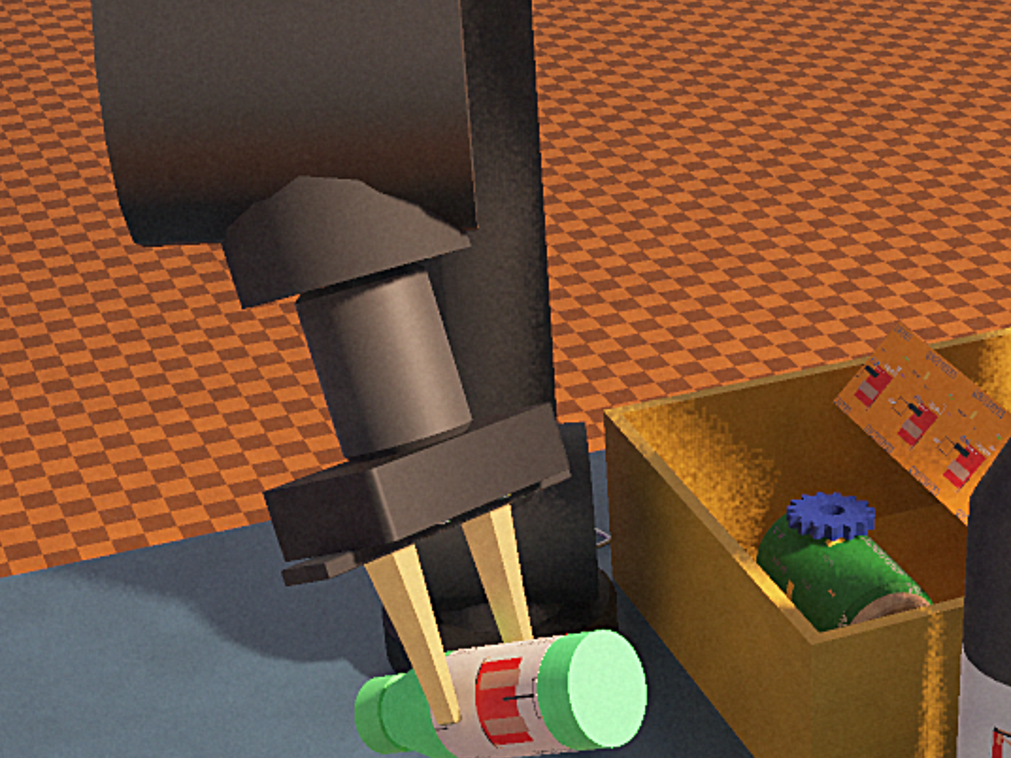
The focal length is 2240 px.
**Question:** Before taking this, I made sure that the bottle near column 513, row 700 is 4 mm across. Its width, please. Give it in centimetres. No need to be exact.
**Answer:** 4 mm can't be right. It looks like about 4cm.

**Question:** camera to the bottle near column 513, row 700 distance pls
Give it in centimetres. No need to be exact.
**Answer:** About 80cm.

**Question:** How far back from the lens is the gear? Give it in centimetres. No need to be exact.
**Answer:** About 135cm.

